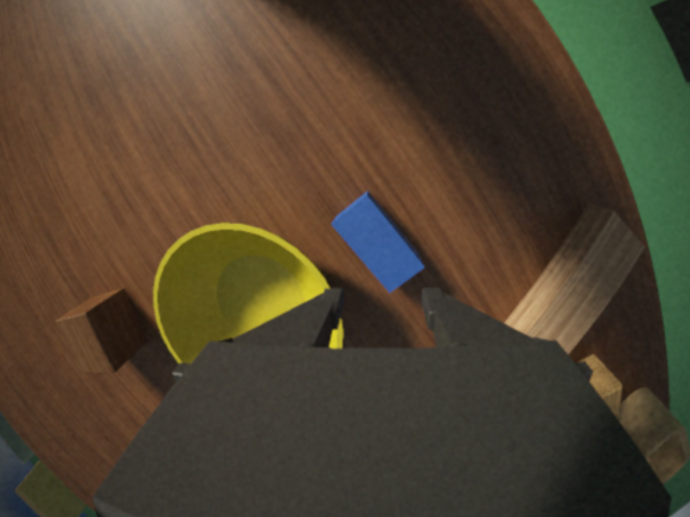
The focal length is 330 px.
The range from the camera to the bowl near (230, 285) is 20.8cm.
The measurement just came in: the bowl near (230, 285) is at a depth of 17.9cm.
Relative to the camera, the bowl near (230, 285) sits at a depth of 17.9cm.
